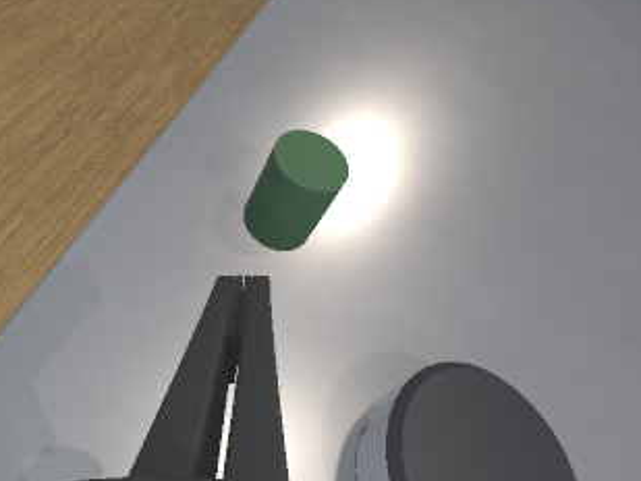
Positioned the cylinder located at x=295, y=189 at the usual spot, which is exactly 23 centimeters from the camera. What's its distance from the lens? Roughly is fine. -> 23 centimeters.
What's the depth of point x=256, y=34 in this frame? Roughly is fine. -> About 37 centimeters.
